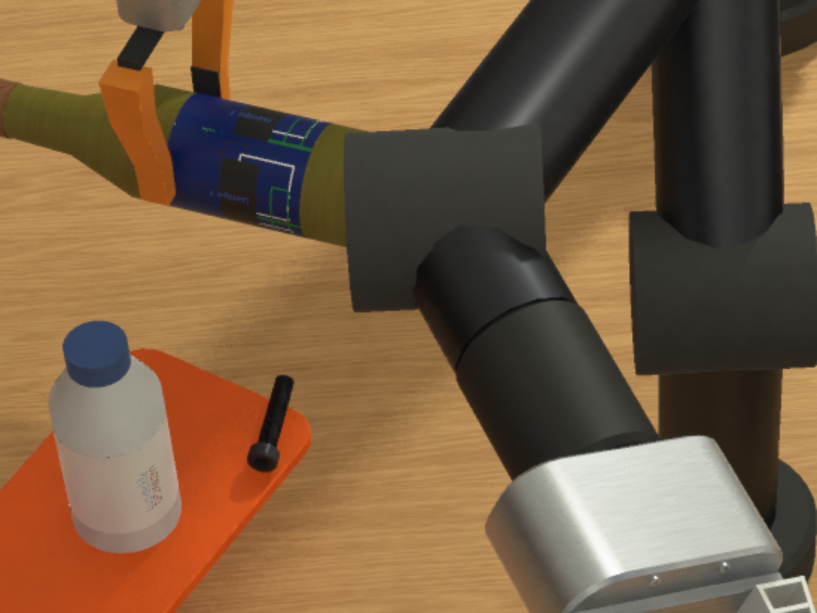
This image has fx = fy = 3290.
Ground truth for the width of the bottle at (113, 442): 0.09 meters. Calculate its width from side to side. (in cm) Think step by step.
Real size = 9.0 cm (given)
Answer: 9.0 cm
